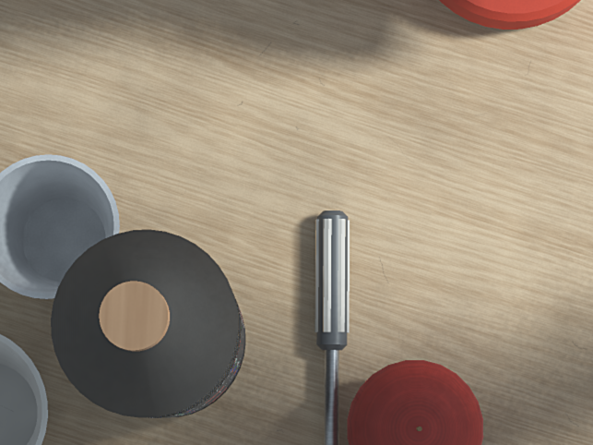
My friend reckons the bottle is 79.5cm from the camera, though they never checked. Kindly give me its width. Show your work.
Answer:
Distance ≈ 107.6 cm
Edge pixels: (51, 323), (243, 323)
Size in the image = 243 - 51 = 192 px
Focal length ≈ 2300 px
Actual size = distance * size in the image / focal length = 107.6 * 192 / 2300 = 9.0 cm
